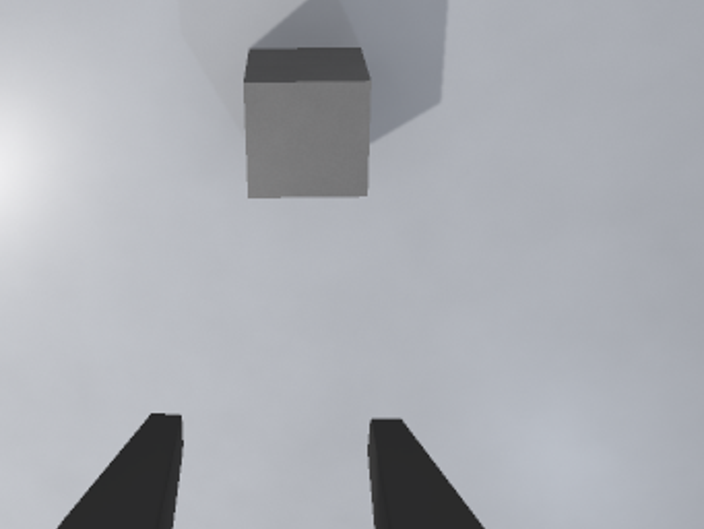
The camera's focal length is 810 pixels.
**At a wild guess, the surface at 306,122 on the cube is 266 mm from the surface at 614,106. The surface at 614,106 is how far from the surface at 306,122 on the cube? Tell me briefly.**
Straight line: 113 mm.

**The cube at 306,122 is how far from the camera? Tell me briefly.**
I'd estimate 238 mm.

